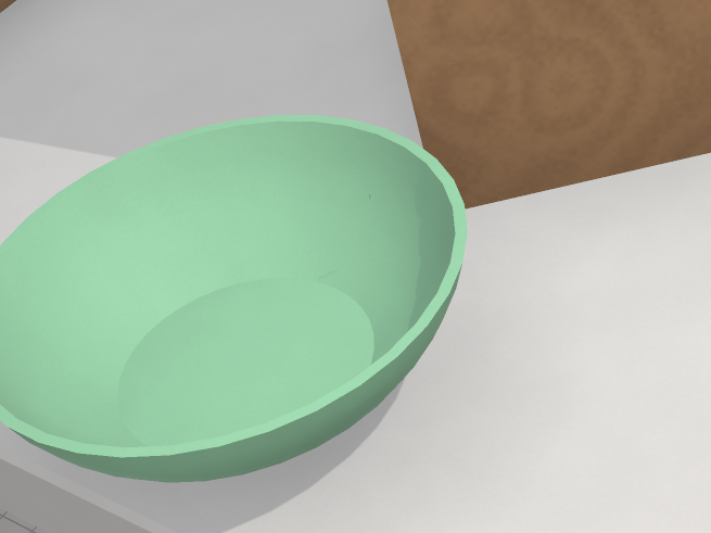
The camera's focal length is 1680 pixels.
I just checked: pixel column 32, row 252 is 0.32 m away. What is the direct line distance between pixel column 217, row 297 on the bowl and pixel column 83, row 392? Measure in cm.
About 3.5 cm.
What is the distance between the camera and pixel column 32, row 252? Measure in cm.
32 cm.
